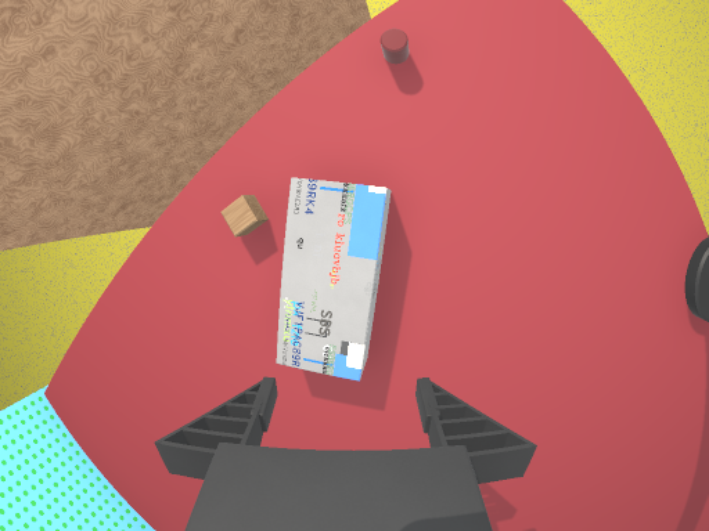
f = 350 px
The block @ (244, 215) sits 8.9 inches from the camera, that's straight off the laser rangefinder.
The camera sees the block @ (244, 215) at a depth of 8.9 inches.
